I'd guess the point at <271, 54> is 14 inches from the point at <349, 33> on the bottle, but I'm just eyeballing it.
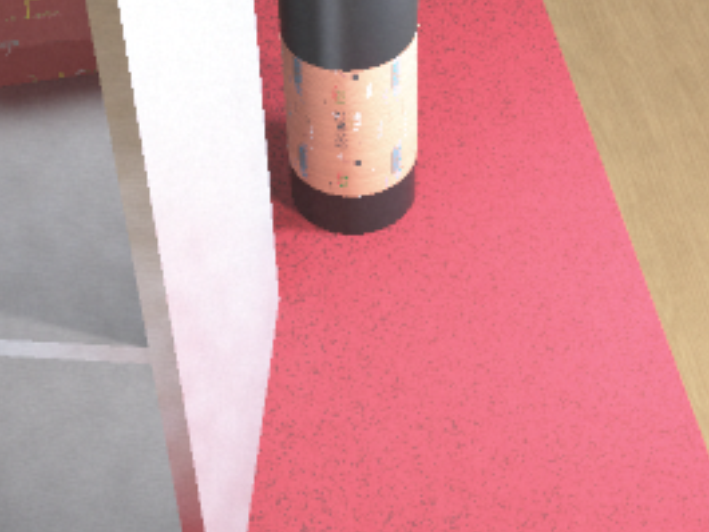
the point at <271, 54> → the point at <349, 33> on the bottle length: 11 inches
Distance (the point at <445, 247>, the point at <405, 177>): 2 inches
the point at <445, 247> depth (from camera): 46 inches
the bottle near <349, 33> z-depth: 40 inches
